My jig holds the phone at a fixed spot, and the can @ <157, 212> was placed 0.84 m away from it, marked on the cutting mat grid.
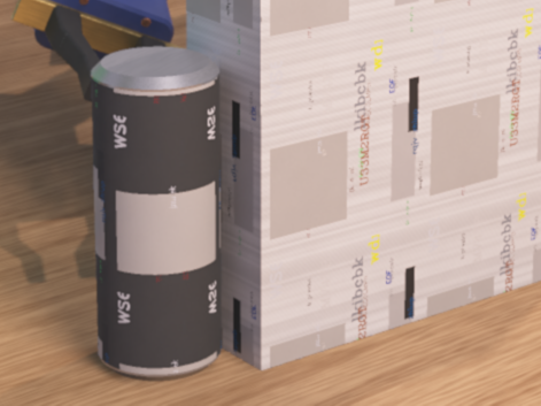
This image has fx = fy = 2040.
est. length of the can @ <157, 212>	0.14 m.
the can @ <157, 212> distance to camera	0.84 m.
